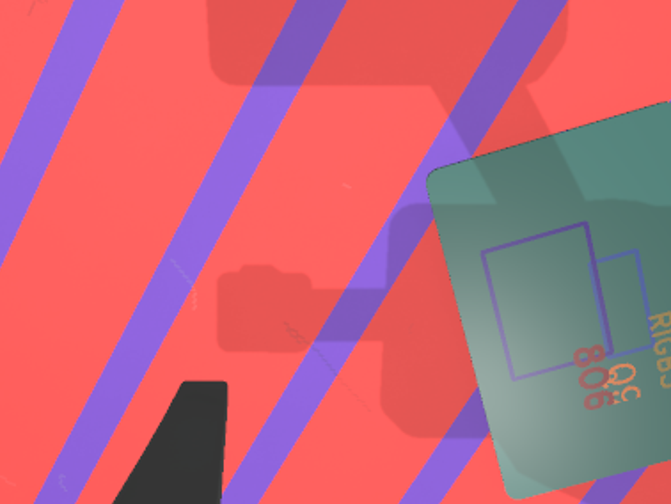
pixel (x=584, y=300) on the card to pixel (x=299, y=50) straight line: 3 inches
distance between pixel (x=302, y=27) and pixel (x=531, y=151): 2 inches
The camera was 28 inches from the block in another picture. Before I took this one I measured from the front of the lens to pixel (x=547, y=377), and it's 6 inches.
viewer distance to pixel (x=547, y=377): 6 inches
